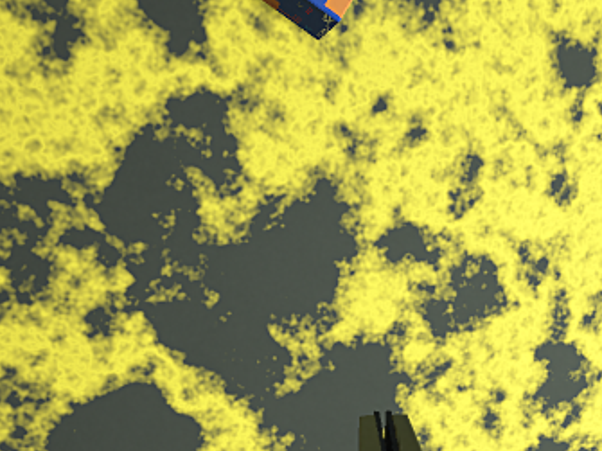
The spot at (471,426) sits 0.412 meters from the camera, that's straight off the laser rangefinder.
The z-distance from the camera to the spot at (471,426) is 0.412 meters.
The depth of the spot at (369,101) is 0.37 meters.
